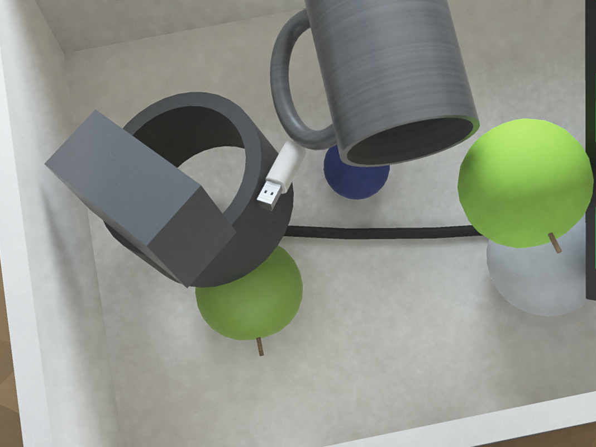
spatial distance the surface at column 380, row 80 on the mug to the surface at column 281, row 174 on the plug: 8.2 cm
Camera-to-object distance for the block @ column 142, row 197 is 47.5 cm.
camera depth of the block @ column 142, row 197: 47.5 cm
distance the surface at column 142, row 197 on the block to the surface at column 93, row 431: 13.5 cm
